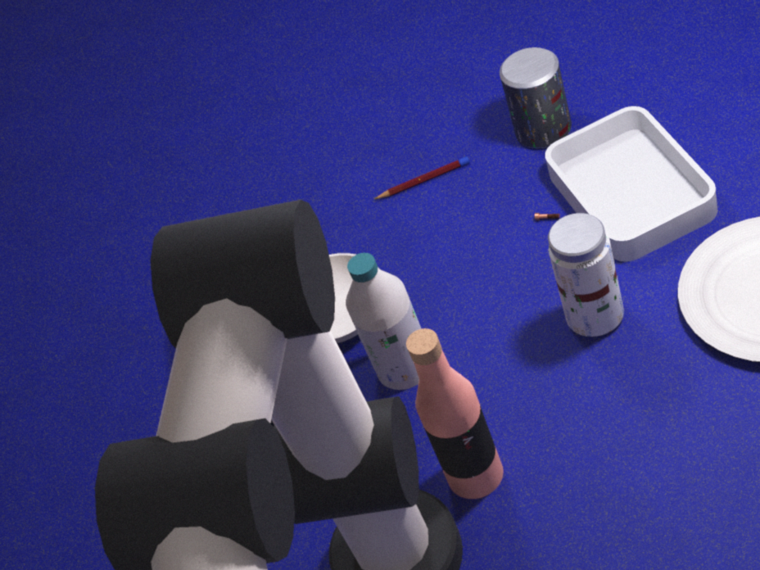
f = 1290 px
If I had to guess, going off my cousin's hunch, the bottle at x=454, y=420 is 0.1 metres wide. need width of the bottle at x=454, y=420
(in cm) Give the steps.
Distance from the camera ≈ 124.7 cm
Edge pixels: (422, 424), (478, 402)
Span in the image = √((478 − 422)² + (424 − 402)²) = 60 px
True span = distance from the camera × span in the image ÷ focal length = 124.7 × 60 ÷ 1290 = 5.8 cm
